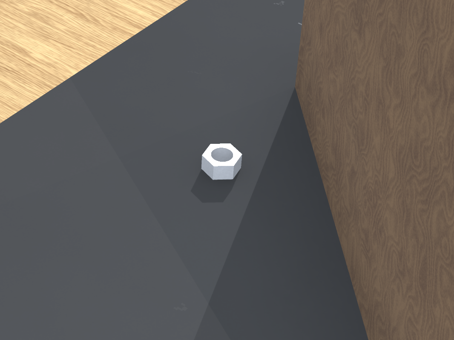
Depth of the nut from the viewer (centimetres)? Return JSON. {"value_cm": 44.9}
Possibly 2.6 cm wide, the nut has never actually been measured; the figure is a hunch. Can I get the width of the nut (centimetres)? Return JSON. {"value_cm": 1.4}
